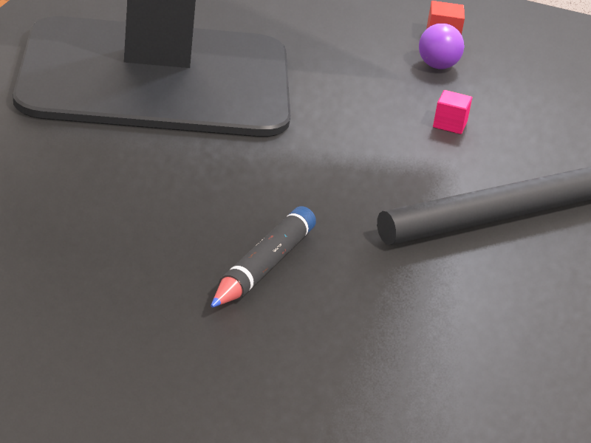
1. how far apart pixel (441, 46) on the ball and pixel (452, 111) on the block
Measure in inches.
approximately 4 inches
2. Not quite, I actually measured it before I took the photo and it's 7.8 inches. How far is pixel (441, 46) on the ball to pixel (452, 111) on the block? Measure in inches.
7.8 inches
